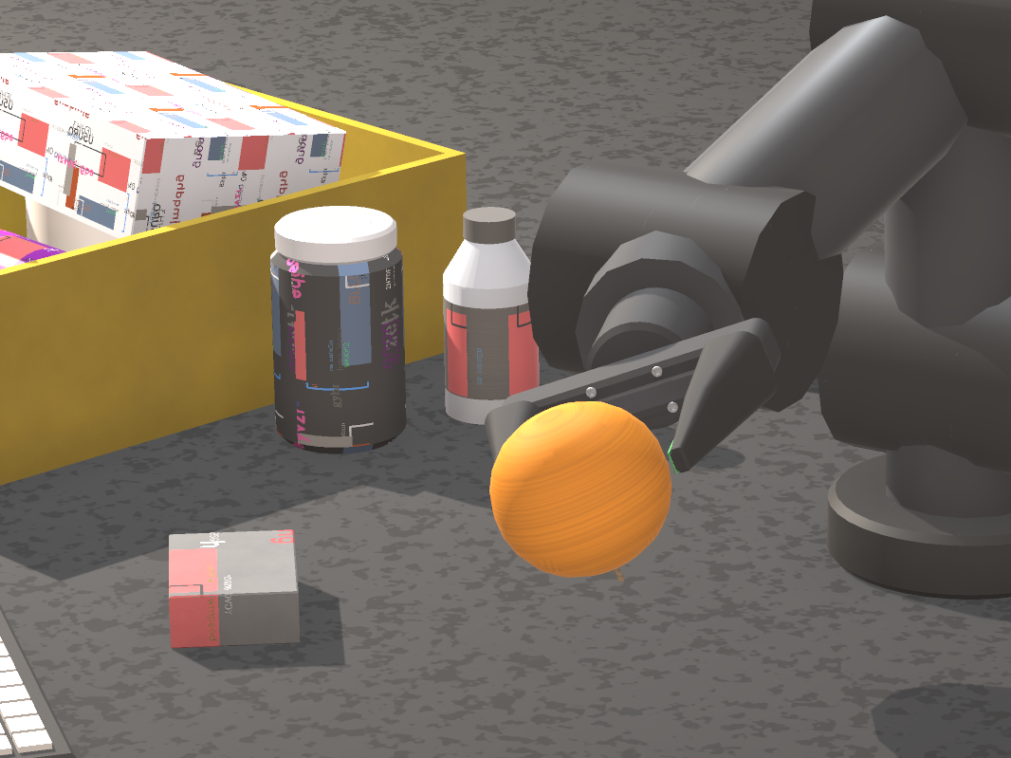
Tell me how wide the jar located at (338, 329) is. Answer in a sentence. Edge to edge, the jar located at (338, 329) spans 0.07 metres.
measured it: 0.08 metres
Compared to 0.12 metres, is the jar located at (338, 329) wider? No.
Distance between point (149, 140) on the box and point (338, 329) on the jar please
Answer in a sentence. A string stretched from point (149, 140) on the box to point (338, 329) on the jar would measure 0.17 metres.
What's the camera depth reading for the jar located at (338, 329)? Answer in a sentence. Seen from the camera, the jar located at (338, 329) lies at a depth of 2.76 metres.
